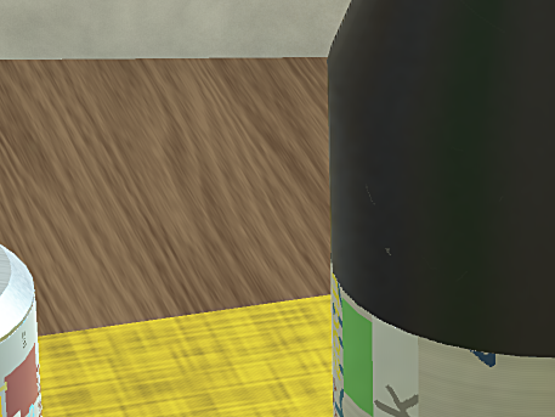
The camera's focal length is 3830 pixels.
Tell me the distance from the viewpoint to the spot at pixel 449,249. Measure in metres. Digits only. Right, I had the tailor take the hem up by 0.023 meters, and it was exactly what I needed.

0.613

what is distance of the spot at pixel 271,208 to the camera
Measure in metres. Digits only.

2.846

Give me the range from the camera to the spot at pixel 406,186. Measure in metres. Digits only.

0.614

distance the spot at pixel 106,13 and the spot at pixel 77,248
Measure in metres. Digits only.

0.352

